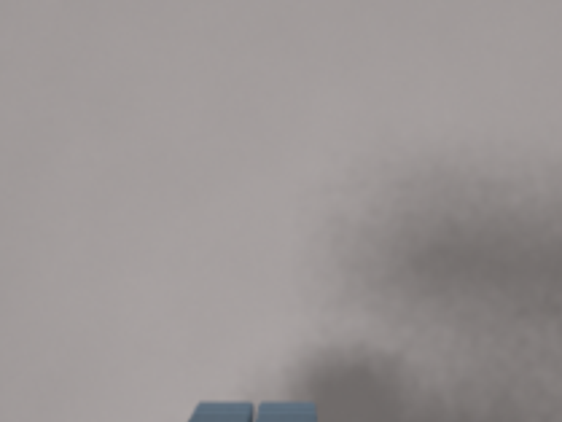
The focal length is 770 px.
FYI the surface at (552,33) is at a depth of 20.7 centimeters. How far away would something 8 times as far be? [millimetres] 1656 millimetres
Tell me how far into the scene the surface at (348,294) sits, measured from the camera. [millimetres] approx. 193 millimetres
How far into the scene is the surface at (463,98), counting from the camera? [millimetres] approx. 204 millimetres
